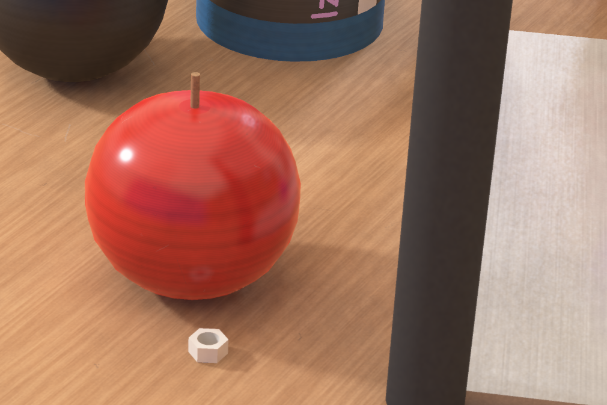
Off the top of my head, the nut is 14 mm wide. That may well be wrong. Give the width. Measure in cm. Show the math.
Depth ≈ 54.5 cm
Opposite edges: (189, 344), (228, 346)
Span in pixels = √((228 - 189)² + (346 - 344)²) = 39 px
Focal length ≈ 1960 px
Actual span = depth · span in pixels / focal length = 54.5 · 39 / 1960 = 1.1 cm
